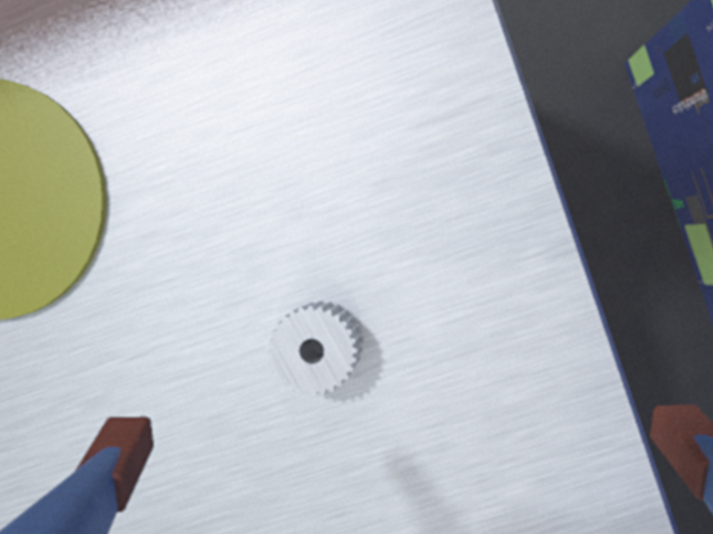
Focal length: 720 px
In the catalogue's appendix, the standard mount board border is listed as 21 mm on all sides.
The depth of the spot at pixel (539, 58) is 1062 mm.
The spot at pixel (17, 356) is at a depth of 271 mm.
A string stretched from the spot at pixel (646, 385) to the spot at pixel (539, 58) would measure 512 mm.
